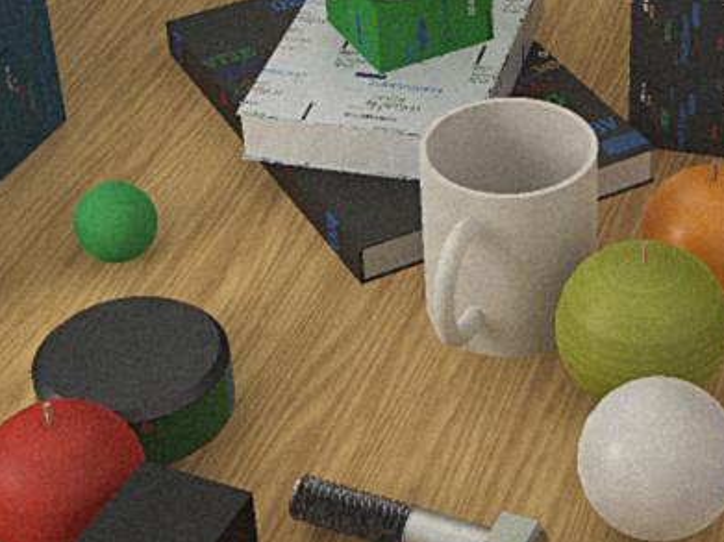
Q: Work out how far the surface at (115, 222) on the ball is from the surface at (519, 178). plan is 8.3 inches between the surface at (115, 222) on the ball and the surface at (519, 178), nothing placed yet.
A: 7.6 inches
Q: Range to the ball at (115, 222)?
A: 38.4 inches
